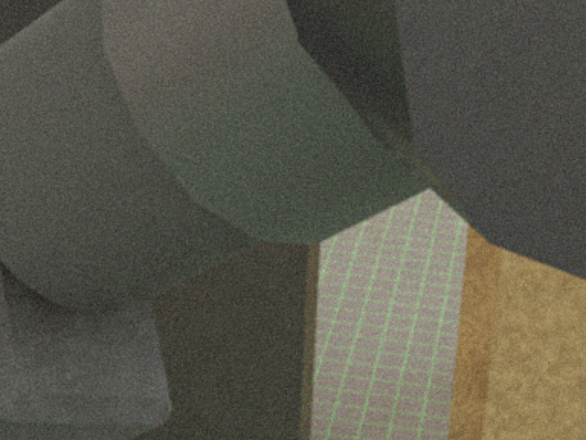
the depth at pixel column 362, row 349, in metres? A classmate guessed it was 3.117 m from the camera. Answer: 2.385 meters
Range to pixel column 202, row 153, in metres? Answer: 0.287 meters
